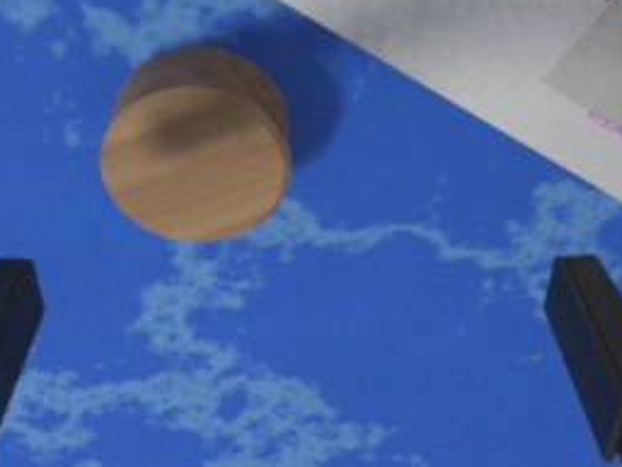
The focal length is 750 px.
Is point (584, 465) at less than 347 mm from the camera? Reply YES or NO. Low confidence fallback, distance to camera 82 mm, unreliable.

YES

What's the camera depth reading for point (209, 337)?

215 mm

